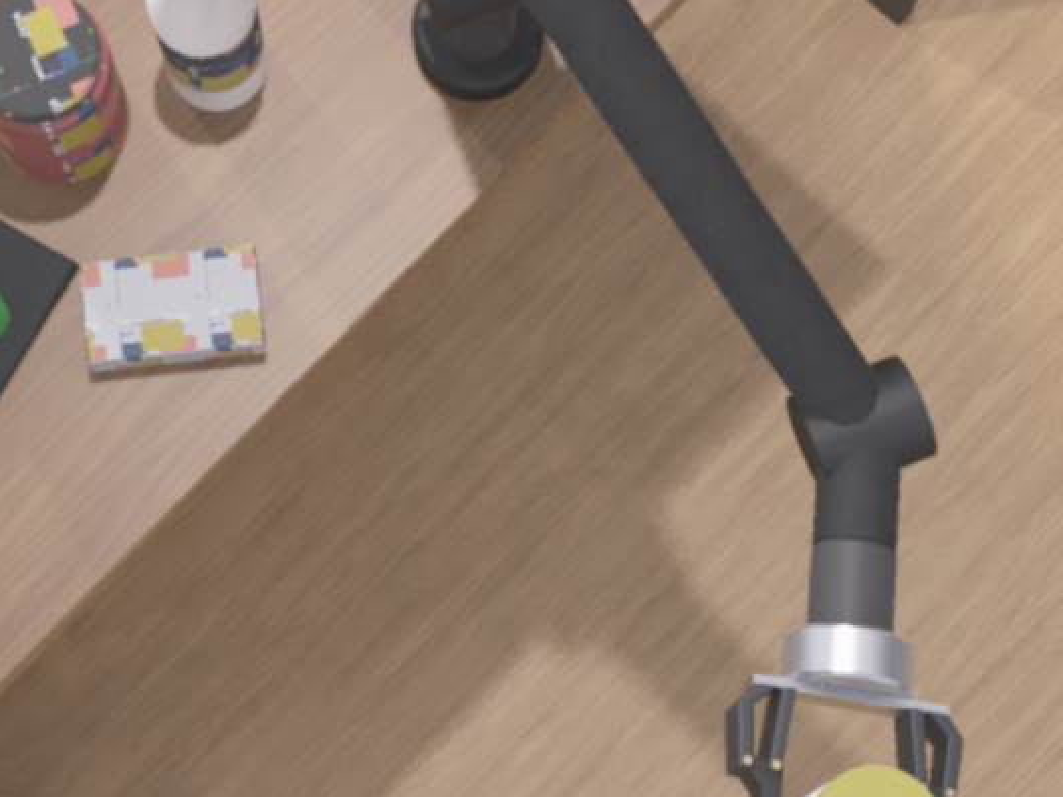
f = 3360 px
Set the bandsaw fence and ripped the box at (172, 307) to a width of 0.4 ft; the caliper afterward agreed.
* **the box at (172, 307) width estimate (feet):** 0.4
